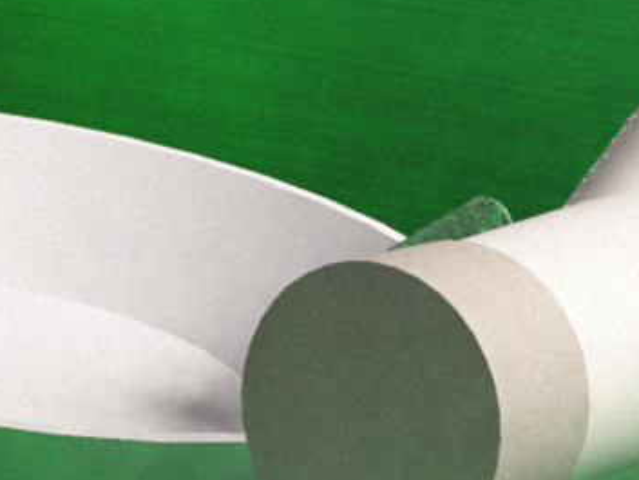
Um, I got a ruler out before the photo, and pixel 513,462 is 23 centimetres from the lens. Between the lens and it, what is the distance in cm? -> 23 centimeters
